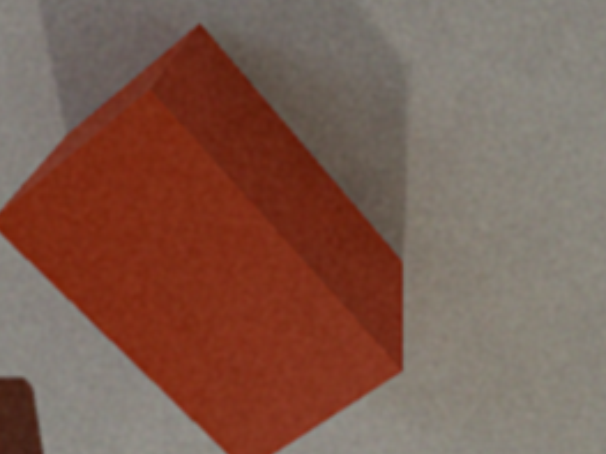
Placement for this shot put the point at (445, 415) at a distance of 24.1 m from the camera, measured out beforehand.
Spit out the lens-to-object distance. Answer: That 24.1 m doesn't fit this picture. I'd estimate 24.1 centimetres.
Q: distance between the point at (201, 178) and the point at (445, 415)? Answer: around 10 centimetres
